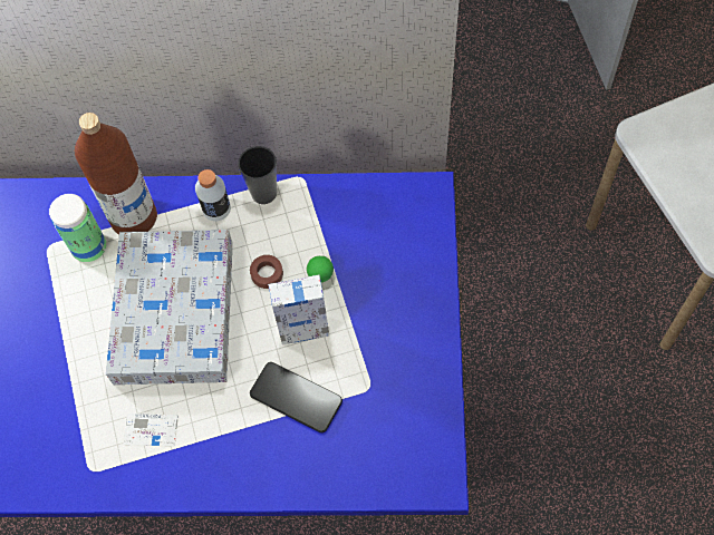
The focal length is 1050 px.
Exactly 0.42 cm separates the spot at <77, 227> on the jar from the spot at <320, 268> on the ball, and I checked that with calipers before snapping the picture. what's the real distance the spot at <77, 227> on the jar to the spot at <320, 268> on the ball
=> It looks closer to 0.42 metres, so I'd double-check that 0.42 cm.
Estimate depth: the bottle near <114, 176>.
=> About 1.72 metres
